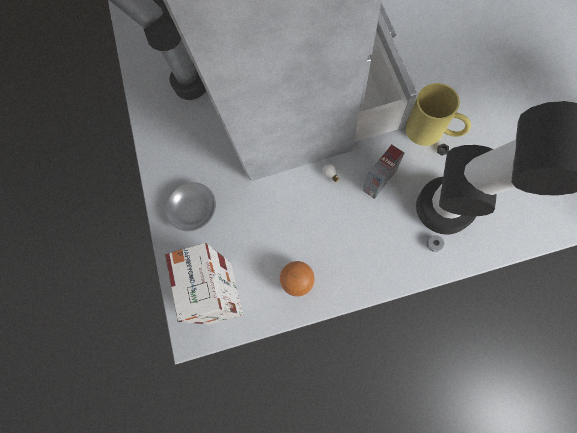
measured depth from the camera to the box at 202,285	56.4 centimetres
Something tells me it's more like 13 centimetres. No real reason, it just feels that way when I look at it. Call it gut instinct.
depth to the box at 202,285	56.4 centimetres
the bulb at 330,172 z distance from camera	75.5 centimetres
